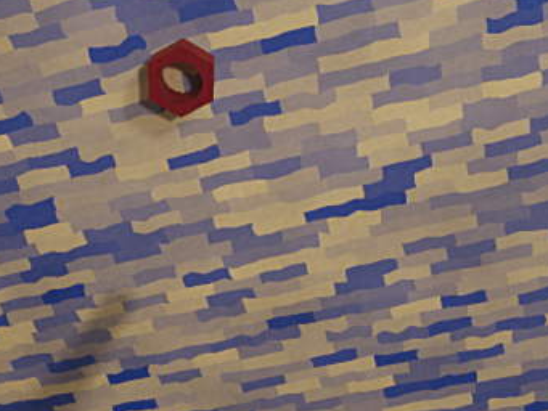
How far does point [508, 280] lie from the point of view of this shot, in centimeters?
Point [508, 280] sits about 38.7 cm away.
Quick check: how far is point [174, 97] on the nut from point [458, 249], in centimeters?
Roughly 18.5 cm in a straight line.
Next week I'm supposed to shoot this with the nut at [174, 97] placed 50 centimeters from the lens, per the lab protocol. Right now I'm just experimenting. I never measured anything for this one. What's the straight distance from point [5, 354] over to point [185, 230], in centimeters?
Looks like 14.5 cm.
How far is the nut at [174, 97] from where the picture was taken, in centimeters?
It's about 30.9 cm away.
